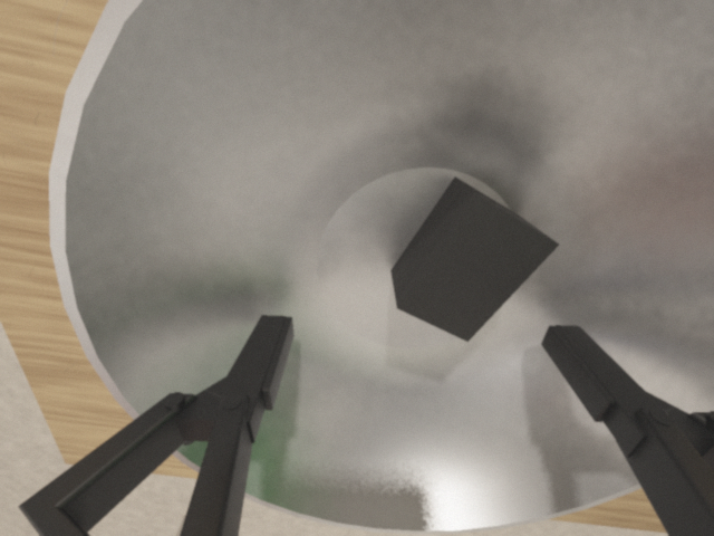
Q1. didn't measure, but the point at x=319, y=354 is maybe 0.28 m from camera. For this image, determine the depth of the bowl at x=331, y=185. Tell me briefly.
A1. Approximately 0.107 m.

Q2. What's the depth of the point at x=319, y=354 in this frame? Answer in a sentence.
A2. The depth is 0.138 m.

